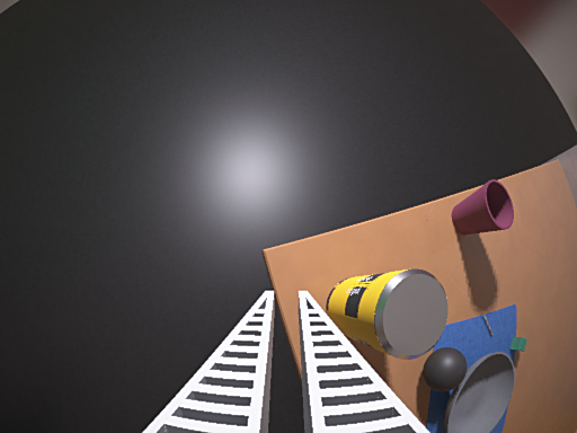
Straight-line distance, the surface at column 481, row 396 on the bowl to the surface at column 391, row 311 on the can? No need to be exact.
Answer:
Approximately 0.33 m.
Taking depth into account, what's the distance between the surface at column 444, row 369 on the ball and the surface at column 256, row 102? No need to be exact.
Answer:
Estimated: 1.12 m.
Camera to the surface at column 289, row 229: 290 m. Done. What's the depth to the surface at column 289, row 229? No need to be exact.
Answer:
It looks closer to 0.92 m, so I'd double-check that 290 m.
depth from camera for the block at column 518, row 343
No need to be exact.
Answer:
The camera is 0.27 m from the block at column 518, row 343.
